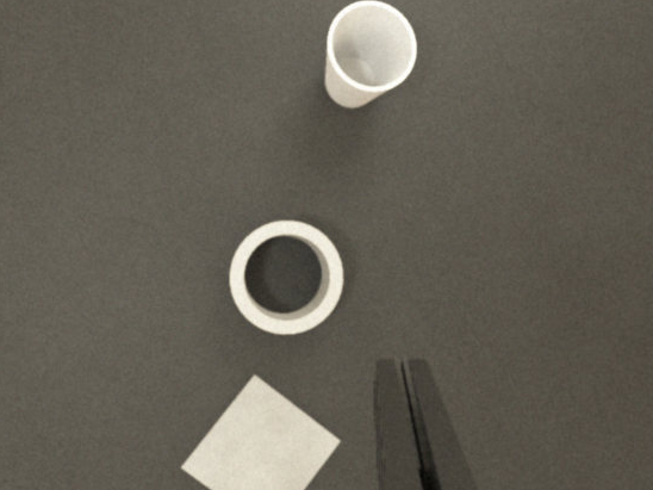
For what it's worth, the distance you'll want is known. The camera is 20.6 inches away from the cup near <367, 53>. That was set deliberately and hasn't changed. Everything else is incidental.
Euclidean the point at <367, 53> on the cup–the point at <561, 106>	10.1 inches.
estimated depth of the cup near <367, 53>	20.6 inches.
